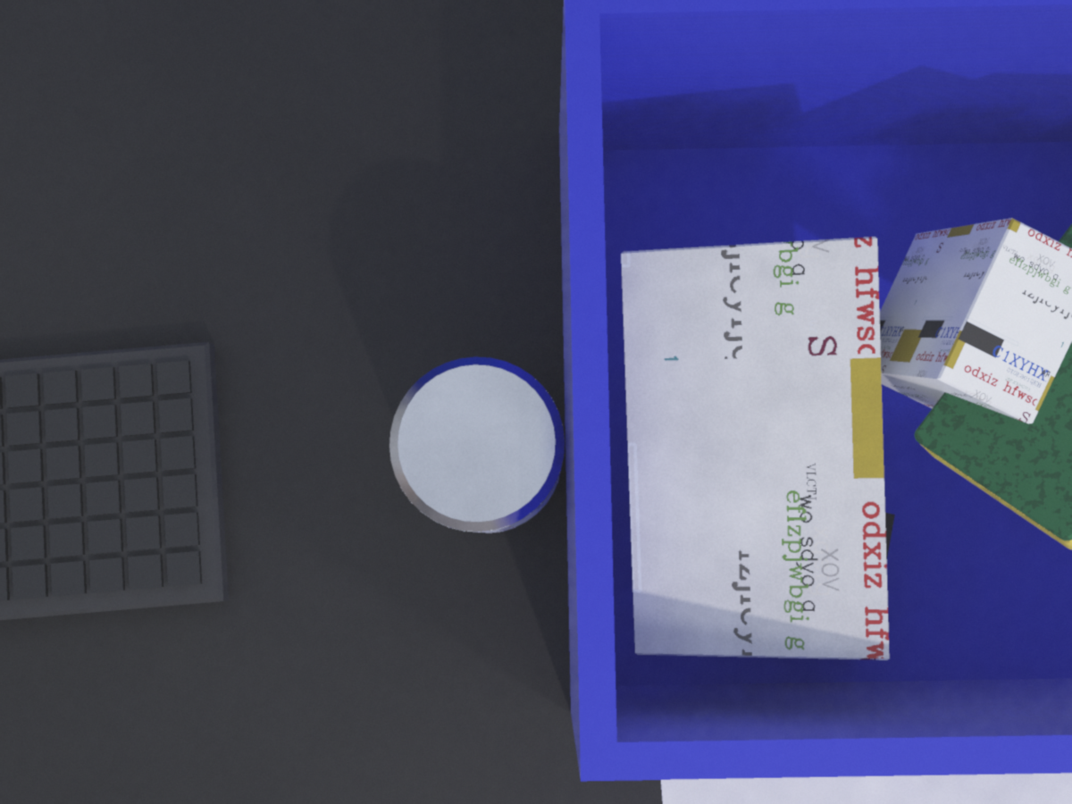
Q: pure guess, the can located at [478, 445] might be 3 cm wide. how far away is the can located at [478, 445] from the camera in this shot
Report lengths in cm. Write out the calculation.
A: Actual span ≈ 7.3 cm
Opposite edges: (392, 425), (561, 463)
Span in the image = sqrt((561 - 392)^2 + (463 - 425)^2) = 173 px
Focal length ≈ 1220 px
Distance from the camera = focal length * actual span / span in the image = 1220 * 7.3 / 173 = 51.5 cm
